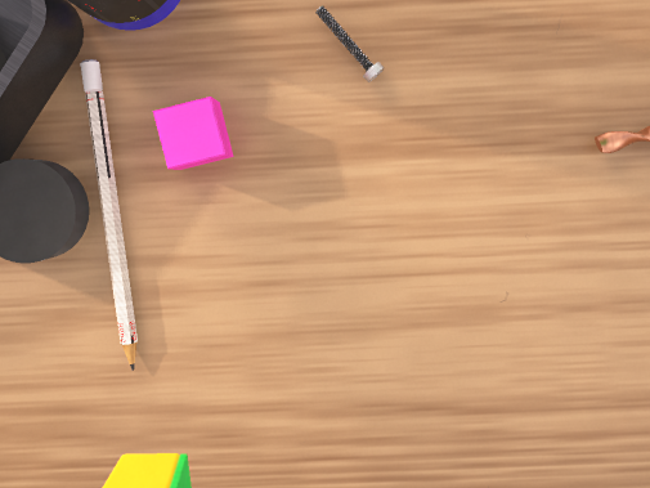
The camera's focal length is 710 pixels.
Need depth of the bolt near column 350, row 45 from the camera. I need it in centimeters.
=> Estimated at 30.6 centimetres.
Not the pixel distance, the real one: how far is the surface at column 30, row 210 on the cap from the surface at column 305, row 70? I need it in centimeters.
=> 13.4 centimetres
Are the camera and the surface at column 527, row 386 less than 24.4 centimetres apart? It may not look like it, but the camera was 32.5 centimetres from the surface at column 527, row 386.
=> No.
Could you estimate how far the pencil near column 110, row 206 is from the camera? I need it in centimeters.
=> The depth is 31.3 centimetres.
